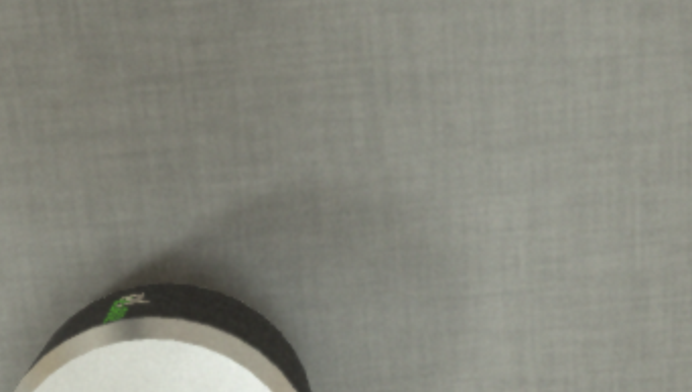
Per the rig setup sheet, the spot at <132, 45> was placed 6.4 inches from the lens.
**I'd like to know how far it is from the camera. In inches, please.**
6.4 inches.

